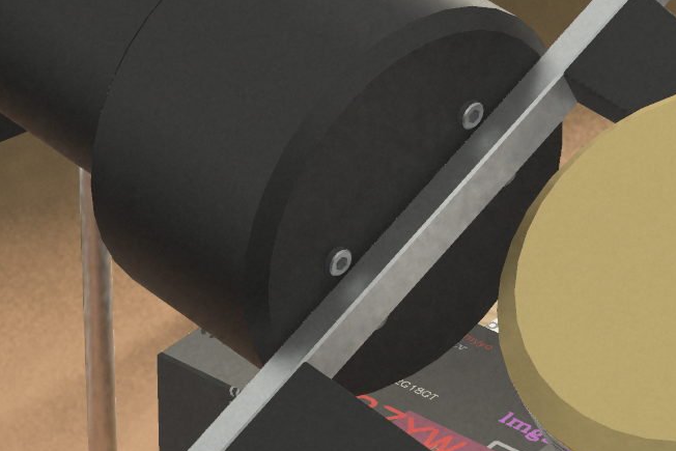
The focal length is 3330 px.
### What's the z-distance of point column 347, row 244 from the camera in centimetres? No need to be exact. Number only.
56

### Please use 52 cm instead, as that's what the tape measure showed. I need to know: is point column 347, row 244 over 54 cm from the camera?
No

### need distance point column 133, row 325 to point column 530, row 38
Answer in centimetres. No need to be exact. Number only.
56

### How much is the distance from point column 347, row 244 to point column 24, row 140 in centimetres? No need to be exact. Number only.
67

